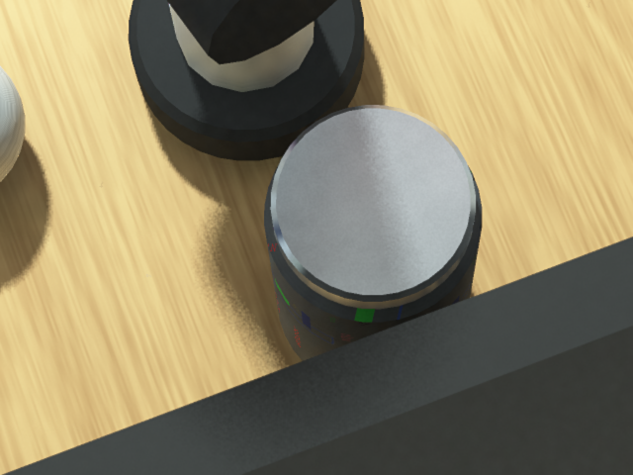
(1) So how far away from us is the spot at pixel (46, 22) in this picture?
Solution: 102.7 centimetres
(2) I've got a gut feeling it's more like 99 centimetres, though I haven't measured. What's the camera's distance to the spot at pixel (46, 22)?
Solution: 102.7 centimetres
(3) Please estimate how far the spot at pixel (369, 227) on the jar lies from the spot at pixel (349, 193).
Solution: 1.5 centimetres
